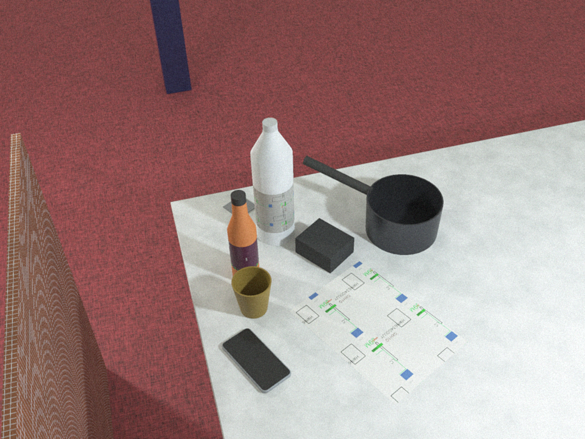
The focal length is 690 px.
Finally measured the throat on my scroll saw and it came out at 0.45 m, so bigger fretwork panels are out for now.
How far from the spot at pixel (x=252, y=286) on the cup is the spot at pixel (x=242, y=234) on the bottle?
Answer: approx 0.12 m
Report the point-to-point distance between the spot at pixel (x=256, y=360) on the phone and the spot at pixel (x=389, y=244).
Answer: About 0.41 m apart.
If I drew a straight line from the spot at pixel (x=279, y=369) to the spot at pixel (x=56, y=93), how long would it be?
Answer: Straight line: 2.27 m.
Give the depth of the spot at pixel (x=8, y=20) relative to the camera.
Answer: The spot at pixel (x=8, y=20) sits about 3.65 m away.
